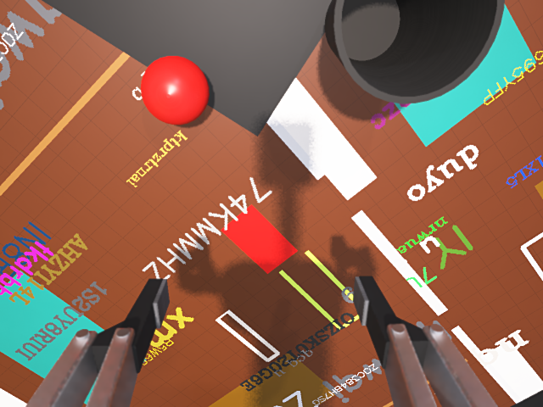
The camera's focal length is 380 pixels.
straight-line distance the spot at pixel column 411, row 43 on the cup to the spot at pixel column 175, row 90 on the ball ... 135 mm.
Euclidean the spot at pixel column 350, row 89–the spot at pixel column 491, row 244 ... 173 mm.
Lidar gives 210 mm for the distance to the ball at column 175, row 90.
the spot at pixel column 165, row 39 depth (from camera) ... 236 mm.
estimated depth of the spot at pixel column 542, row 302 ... 331 mm.
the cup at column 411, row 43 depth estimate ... 215 mm.
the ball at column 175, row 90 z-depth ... 210 mm.
